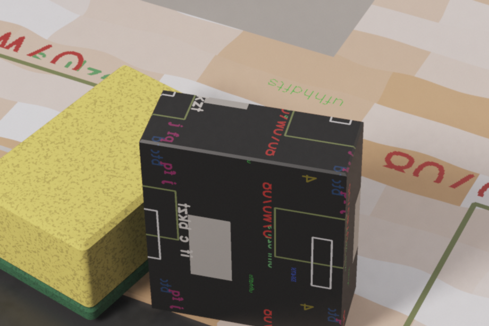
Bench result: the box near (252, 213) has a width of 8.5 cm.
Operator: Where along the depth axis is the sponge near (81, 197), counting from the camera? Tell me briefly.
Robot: The depth of the sponge near (81, 197) is 64.4 cm.
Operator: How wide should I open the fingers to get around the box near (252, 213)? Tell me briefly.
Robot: The box near (252, 213) has a width of 8.5 cm.
